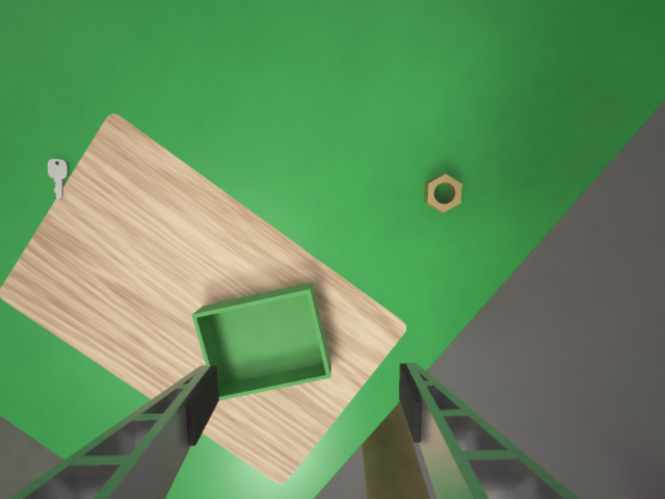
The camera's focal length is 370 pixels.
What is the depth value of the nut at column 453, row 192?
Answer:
Approx. 36.6cm
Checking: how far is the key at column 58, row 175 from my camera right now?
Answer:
Approx. 37.7cm
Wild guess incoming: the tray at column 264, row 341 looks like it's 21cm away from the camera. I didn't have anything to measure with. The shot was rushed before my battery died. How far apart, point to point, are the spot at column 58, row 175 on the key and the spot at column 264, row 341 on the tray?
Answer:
Approx. 26.9cm
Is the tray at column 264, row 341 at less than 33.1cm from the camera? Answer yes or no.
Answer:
No
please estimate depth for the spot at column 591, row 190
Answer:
Approx. 117.2cm
